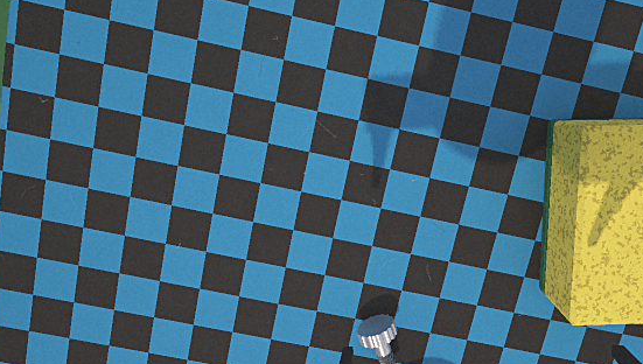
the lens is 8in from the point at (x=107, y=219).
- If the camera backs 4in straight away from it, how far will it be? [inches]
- 12in
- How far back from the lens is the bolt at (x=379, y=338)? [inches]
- 7.4in
